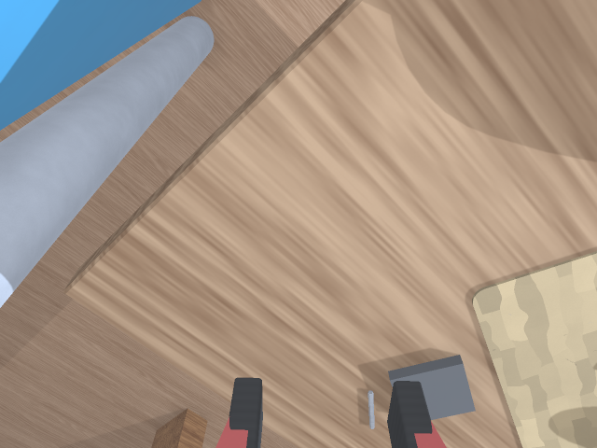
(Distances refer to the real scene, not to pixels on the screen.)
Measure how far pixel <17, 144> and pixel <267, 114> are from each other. 285mm
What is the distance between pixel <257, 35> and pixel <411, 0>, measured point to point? 924mm
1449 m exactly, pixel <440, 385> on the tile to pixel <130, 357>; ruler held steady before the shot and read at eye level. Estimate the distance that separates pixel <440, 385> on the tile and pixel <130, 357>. It looks closer to 1449mm, so I'd double-check that 1449 m.
